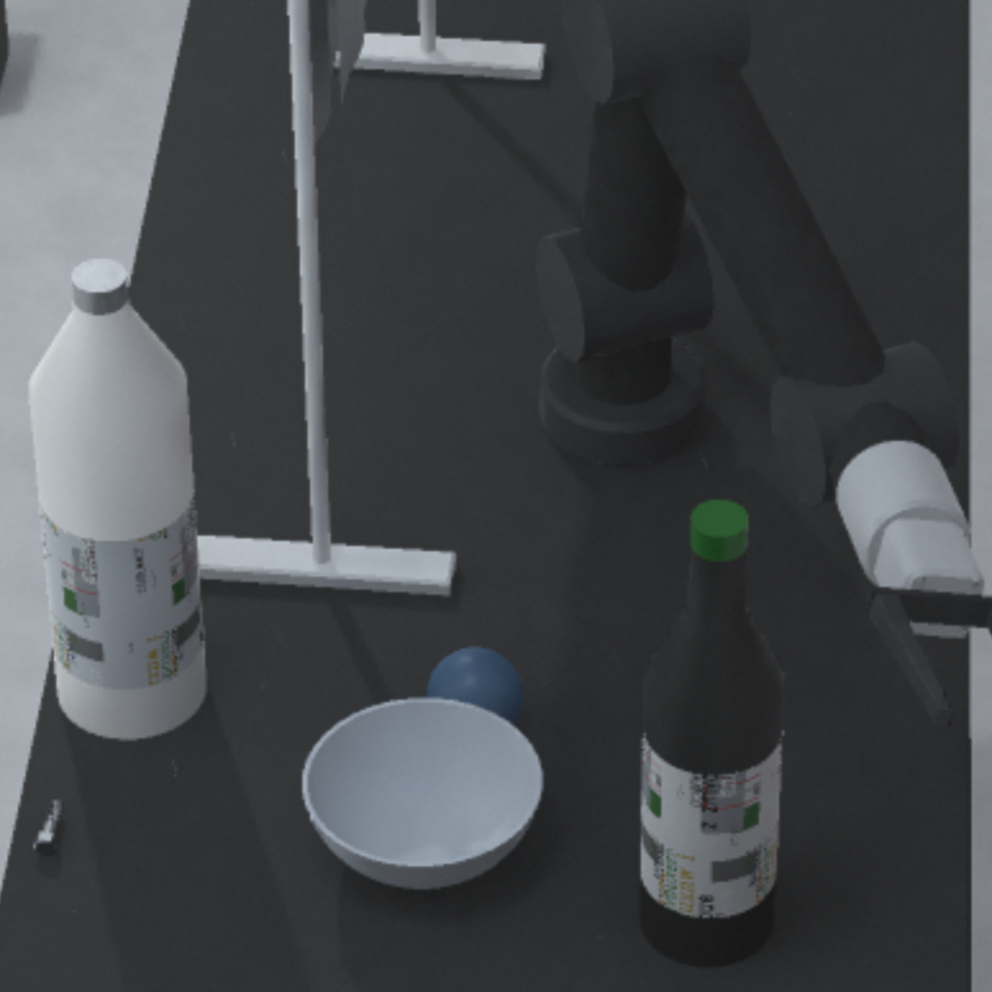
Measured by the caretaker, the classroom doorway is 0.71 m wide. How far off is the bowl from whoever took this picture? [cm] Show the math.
Real span: about 13.4 cm
Edge pixels: (303, 793), (539, 793)
Apparent span = 539 - 303 = 236 px
Focal length: about 4730 px
Depth = focal length * real span / apparent span = 4730 * 13.4 / 236 = 268.6 cm
